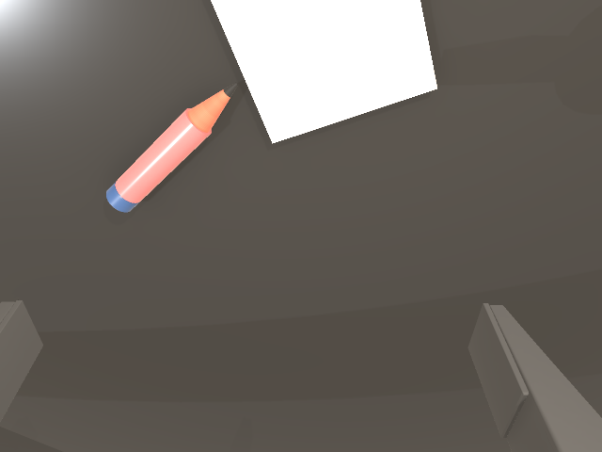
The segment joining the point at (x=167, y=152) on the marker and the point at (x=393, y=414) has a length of 31 cm.
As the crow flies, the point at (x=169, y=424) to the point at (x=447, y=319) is 27 cm.
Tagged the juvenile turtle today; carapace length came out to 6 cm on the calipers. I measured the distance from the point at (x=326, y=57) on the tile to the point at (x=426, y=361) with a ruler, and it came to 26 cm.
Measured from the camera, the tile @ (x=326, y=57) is 24 cm away.
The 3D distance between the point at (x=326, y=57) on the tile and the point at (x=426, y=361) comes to 26 cm.
